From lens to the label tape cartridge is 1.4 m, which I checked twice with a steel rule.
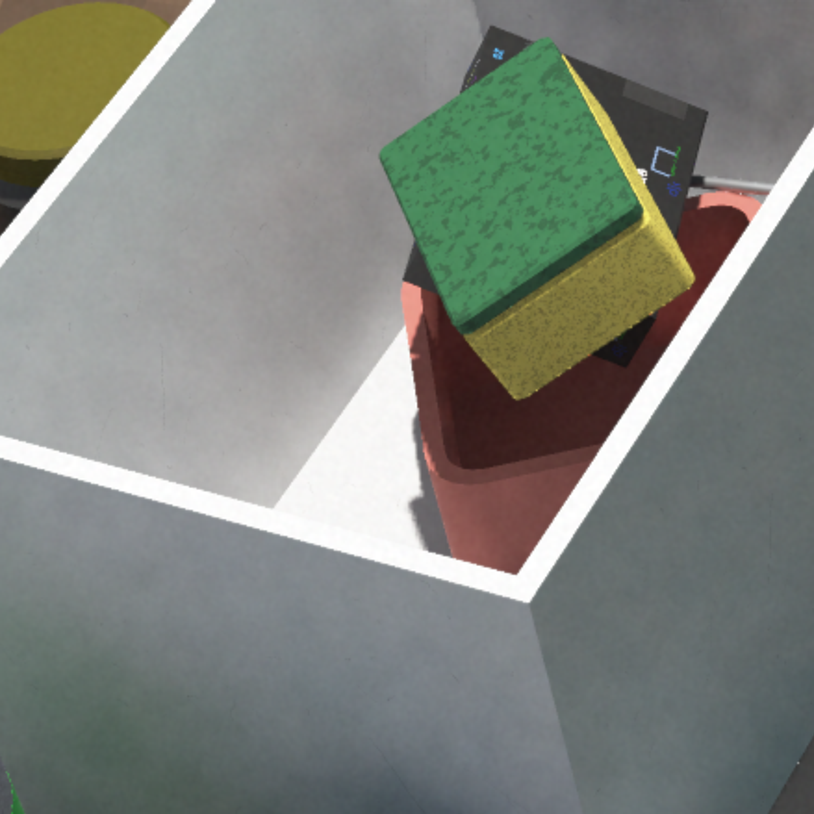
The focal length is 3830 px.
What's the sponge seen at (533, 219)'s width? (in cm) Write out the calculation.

Depth ≈ 101.2 cm
Edges: (434, 283), (627, 155)
Span in the image = √((627 - 434)² + (283 - 155)²) = 232 px
Physical span = depth · span in the image / focal length = 101.2 · 232 / 3830 = 6.1 cm
